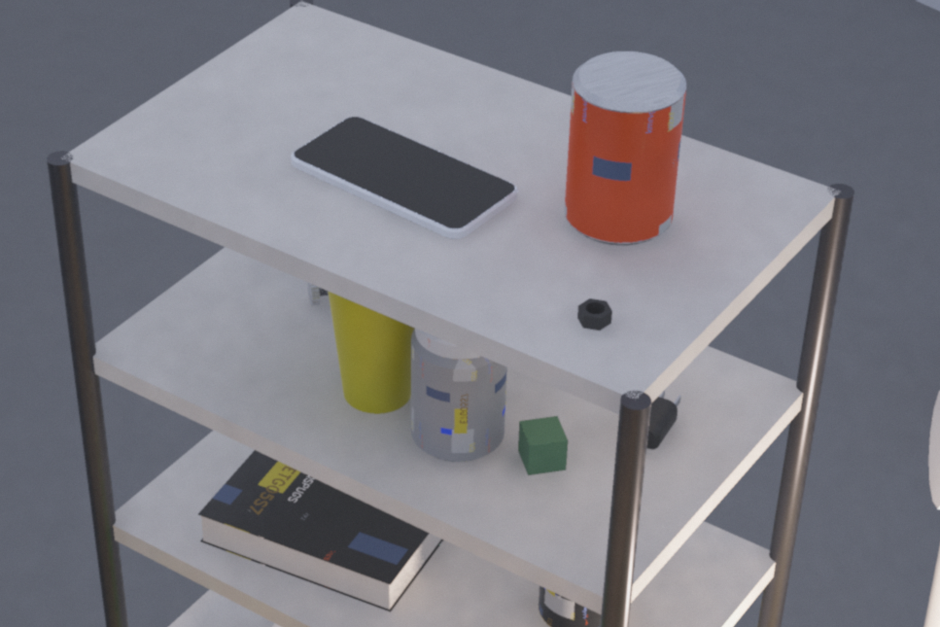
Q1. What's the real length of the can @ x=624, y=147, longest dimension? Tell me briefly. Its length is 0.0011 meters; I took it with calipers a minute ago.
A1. 0.0011 meters can't be right. It looks like about 0.13 meters.

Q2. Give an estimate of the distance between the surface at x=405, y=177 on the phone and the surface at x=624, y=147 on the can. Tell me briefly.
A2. roughly 0.17 meters

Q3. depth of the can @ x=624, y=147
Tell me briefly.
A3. Roughly 1.34 meters.

